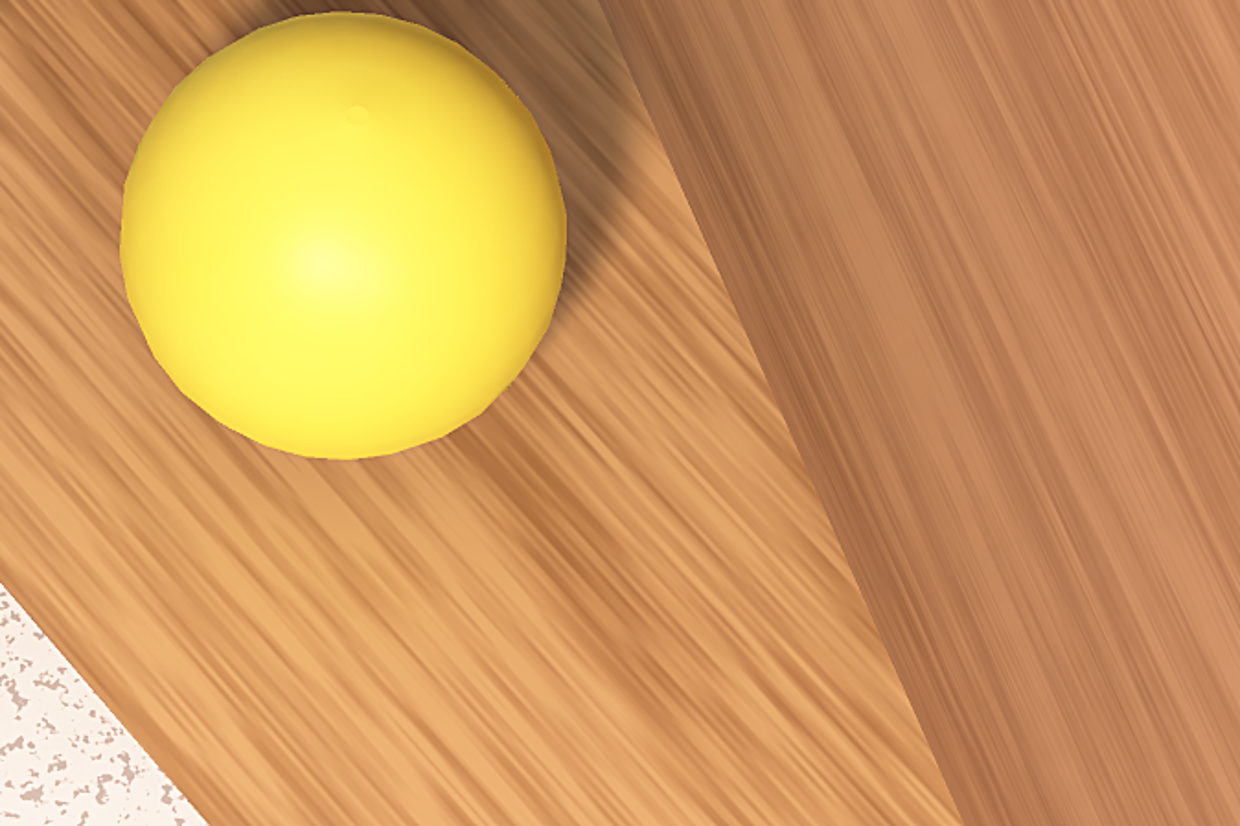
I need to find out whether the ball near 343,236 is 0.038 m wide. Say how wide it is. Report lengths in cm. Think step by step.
Depth ≈ 101.0 cm
Endpoints: (144, 335), (542, 136)
Apparent span = sqrt((542 - 144)^2 + (335 - 136)^2) = 445 px
Focal length ≈ 6860 px
Physical span = depth * apparent span / focal length = 101.0 * 445 / 6860 = 6.6 cm
